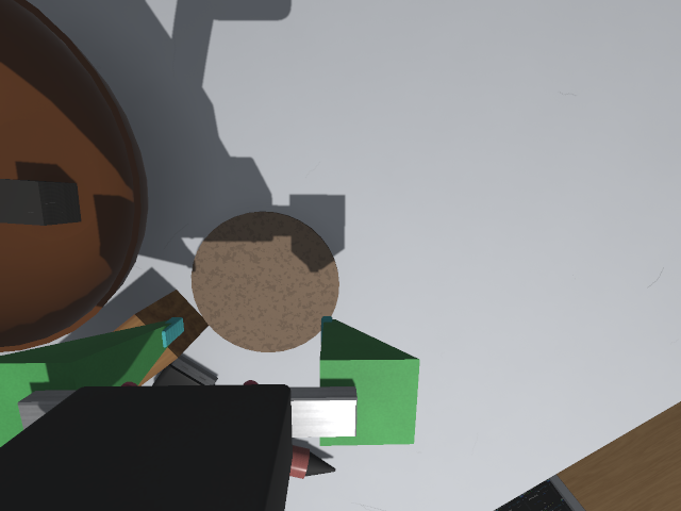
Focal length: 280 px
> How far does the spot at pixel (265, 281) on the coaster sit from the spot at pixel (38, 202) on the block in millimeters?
129 millimetres
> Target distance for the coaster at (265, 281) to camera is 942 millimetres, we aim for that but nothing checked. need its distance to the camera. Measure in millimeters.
192 millimetres
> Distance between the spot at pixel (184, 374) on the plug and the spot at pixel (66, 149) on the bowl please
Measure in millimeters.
161 millimetres
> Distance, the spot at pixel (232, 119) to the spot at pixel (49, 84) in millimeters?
99 millimetres
